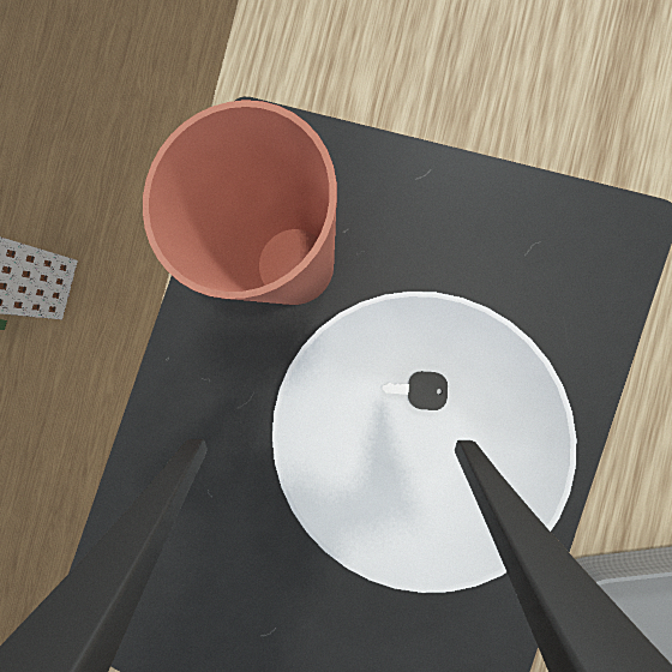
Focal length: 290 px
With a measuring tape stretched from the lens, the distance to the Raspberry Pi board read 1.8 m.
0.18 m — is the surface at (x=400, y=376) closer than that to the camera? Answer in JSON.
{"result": false}

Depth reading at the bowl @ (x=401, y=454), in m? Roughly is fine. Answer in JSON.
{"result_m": 0.21}

